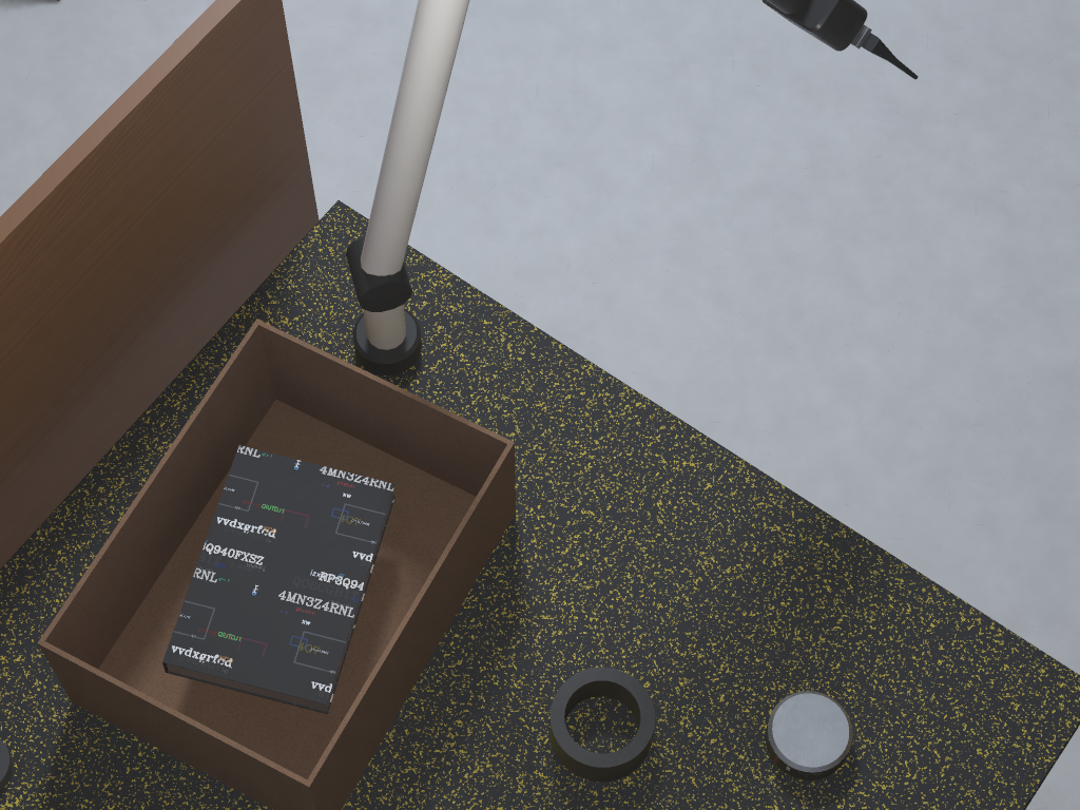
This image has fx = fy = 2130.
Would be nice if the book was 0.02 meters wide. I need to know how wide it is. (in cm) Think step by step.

Distance: about 213.1 cm
Edge pixels: (200, 553), (360, 603)
Size in the image = sqrt((360 - 200)^2 + (603 - 553)^2) = 168 px
Real size = distance * size in the image / focal length = 213.1 * 168 / 2130 = 16.8 cm
